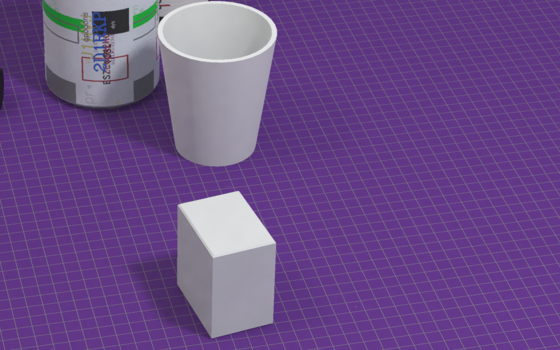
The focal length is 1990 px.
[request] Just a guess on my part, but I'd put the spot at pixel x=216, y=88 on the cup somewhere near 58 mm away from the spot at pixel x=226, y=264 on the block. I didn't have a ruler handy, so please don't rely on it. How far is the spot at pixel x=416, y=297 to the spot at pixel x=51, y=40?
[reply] approx 301 mm
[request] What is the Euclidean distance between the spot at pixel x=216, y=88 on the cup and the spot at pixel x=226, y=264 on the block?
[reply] My estimate is 156 mm.
